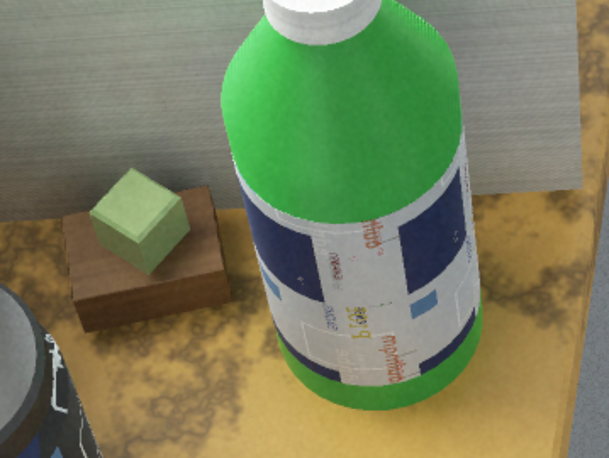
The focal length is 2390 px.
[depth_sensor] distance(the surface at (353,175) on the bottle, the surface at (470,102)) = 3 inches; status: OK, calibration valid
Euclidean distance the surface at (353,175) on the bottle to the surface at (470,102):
3 inches
